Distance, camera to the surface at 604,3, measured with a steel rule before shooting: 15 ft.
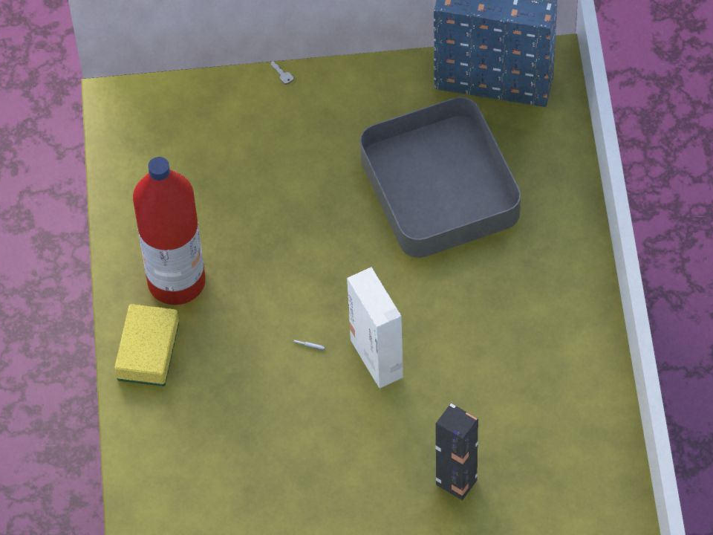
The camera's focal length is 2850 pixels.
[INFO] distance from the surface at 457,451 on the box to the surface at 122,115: 2.3 ft.
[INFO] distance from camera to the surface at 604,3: 15 ft.
